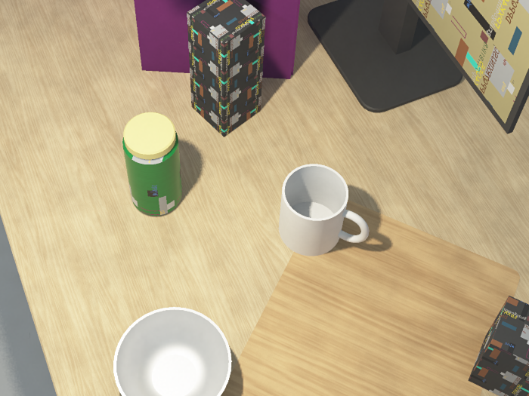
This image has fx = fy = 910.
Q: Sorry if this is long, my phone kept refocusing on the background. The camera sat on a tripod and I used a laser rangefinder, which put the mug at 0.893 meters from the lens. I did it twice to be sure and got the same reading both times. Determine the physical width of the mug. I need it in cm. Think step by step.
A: Distance from the camera = 89.3 cm (as stated)
Opposite edges: (279, 220), (346, 198)
Size in the image = √((346 − 279)² + (220 − 198)²) = 71 px
Actual size = distance from the camera × size in the image / focal length = 89.3 × 71 / 910 = 7.0 cm
